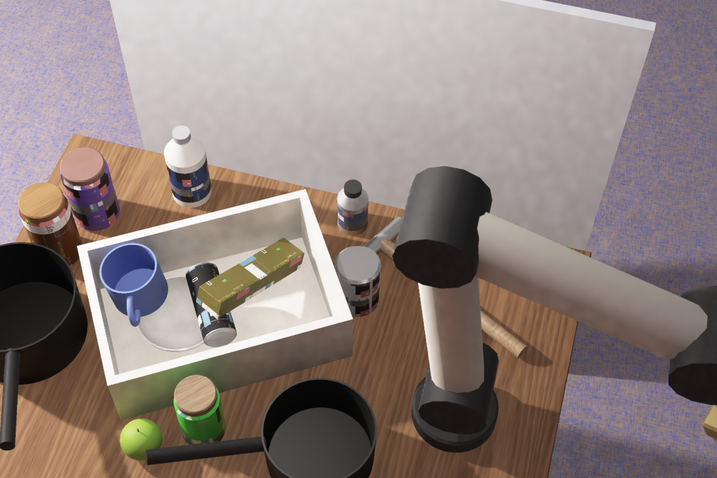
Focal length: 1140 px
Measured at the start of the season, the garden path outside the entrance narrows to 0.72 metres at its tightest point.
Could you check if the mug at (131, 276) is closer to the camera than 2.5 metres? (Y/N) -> Y
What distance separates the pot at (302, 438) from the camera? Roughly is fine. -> About 1.8 metres.
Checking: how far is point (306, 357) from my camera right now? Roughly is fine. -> Looks like 1.8 metres.
